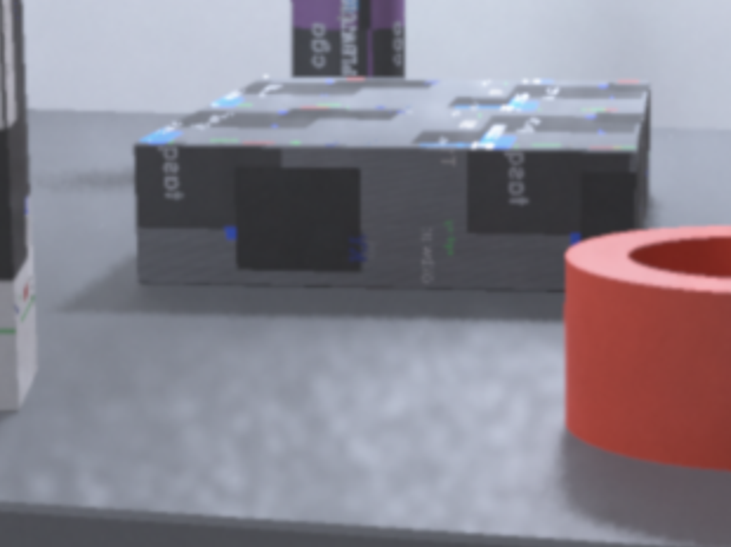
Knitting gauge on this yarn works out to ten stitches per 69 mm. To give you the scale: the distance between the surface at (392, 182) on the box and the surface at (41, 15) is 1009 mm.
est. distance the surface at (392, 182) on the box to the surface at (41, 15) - 1009 mm
